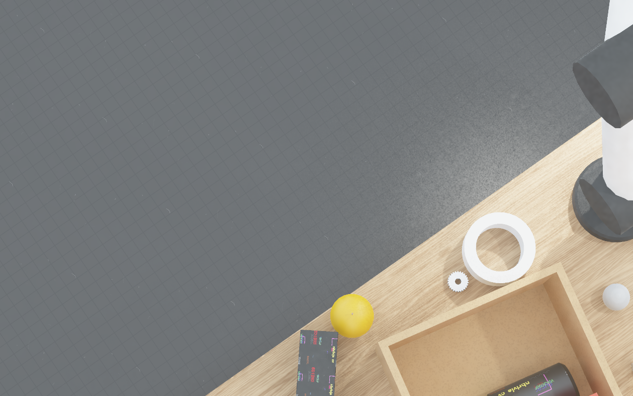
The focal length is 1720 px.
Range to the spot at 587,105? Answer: 11.5 feet
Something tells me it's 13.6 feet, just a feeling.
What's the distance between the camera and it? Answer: 11.5 feet
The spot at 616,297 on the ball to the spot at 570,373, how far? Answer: 0.5 feet
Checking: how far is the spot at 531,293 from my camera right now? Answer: 9 feet
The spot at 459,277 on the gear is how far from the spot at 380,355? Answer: 0.6 feet
